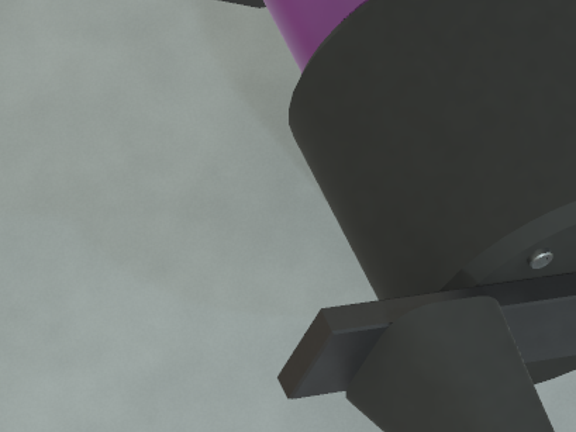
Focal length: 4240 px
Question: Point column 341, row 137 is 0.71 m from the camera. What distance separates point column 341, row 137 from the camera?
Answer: 0.71 m

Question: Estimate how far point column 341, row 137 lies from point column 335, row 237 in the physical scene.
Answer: about 0.345 m

